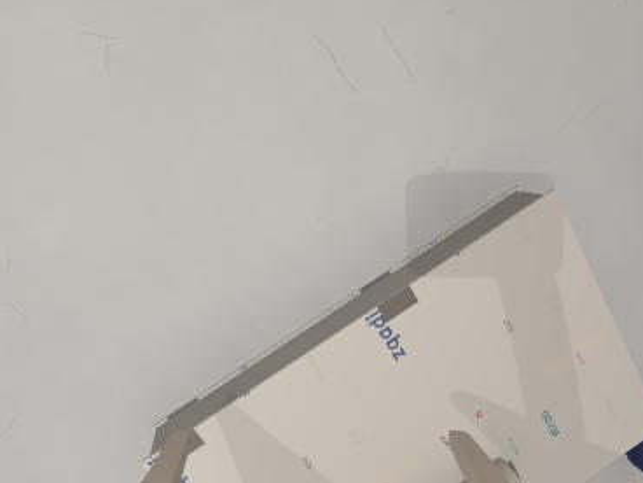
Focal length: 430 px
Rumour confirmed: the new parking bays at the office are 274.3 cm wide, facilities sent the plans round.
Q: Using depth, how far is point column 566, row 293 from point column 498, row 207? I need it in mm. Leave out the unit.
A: 43
